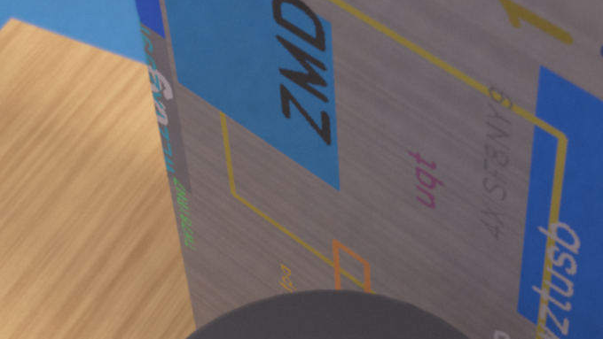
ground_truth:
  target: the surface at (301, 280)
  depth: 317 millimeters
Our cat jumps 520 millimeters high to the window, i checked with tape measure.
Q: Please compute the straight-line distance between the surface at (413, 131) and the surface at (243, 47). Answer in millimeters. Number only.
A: 43
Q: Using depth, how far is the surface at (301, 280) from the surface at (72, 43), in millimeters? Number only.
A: 204
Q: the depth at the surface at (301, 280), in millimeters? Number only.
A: 317
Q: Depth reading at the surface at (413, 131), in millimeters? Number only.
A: 251
